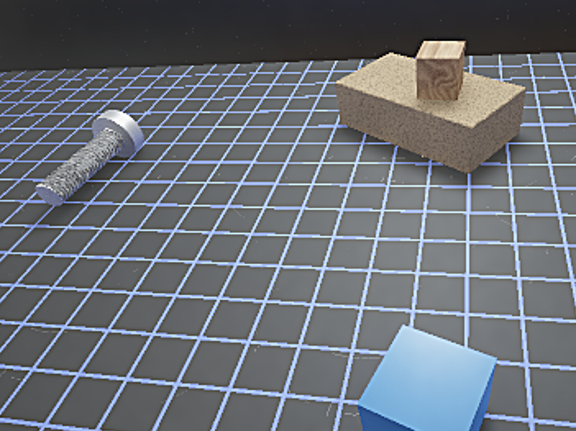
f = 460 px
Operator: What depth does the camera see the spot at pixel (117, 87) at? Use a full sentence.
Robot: In camera coordinates, the spot at pixel (117, 87) has a depth of 581 mm.
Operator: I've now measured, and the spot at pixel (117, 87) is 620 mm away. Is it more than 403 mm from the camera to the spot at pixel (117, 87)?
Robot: yes
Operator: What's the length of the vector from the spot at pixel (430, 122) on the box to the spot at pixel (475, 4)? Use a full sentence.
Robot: Between the spot at pixel (430, 122) on the box and the spot at pixel (475, 4), the distance is 313 mm.
